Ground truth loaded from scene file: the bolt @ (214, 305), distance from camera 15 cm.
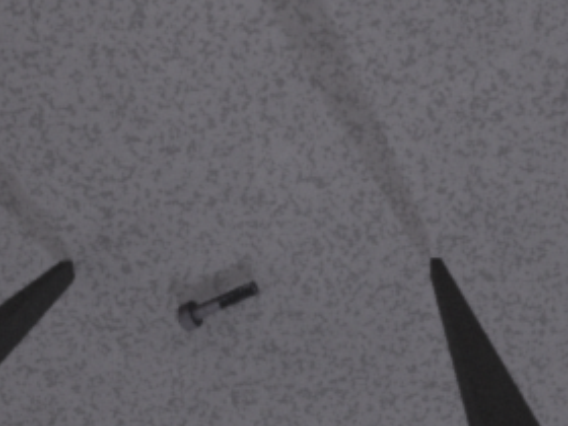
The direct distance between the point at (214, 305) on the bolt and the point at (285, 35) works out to 6.4 cm.
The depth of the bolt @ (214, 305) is 15 cm.
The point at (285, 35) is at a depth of 13.1 cm.
